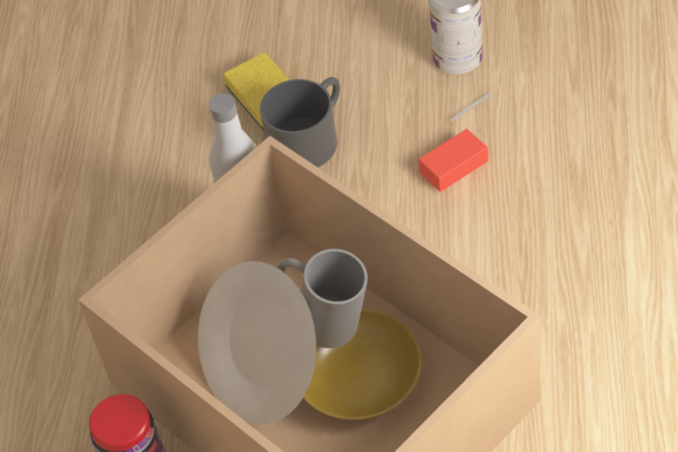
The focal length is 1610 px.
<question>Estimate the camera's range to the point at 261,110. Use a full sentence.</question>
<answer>The point at 261,110 has a depth from the camera of 203 centimeters.</answer>
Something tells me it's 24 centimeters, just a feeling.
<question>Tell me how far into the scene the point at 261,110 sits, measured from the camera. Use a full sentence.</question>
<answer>Seen from the camera, the point at 261,110 lies at a depth of 203 centimeters.</answer>
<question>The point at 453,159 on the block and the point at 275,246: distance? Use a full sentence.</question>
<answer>Measured point to point, the point at 453,159 on the block and the point at 275,246 are 25 centimeters apart.</answer>
